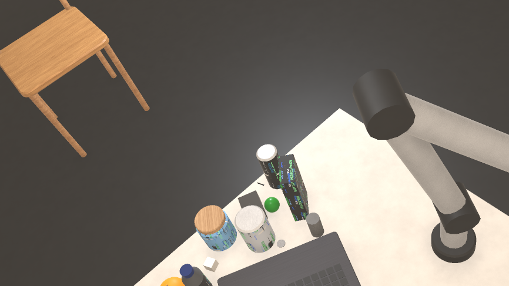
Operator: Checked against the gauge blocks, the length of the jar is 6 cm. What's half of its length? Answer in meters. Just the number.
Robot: 0.03
